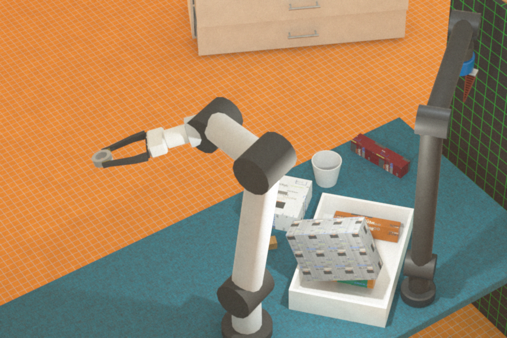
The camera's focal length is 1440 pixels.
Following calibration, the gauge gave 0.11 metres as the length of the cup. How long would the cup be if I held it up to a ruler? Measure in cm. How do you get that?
Actual span ≈ 11.0 cm (given)
There's nothing to calculate: the length is 11.0 cm.
